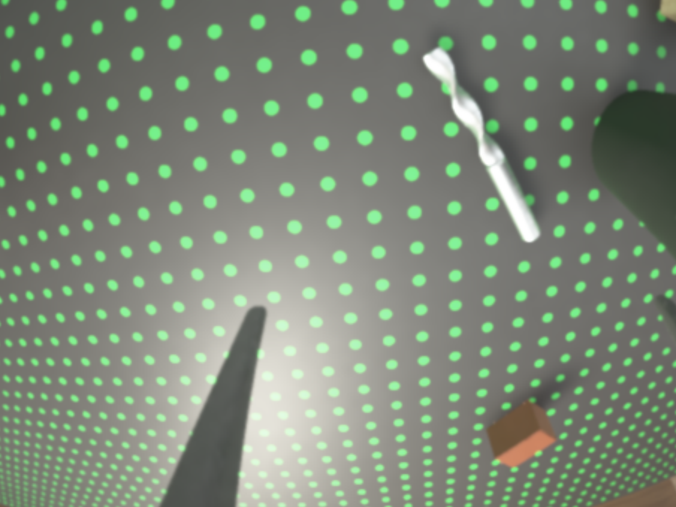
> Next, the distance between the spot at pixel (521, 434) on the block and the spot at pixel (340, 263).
150 mm
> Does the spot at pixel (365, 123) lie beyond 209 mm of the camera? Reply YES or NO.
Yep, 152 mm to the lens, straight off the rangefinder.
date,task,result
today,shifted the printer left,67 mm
NO
